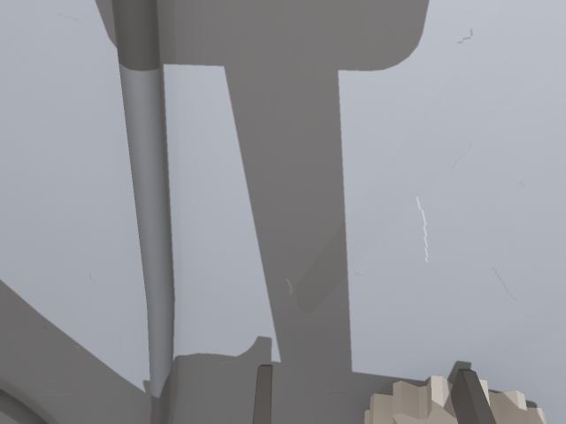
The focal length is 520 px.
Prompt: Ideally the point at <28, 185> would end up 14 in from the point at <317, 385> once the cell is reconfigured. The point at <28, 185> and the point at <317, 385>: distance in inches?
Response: 3.5

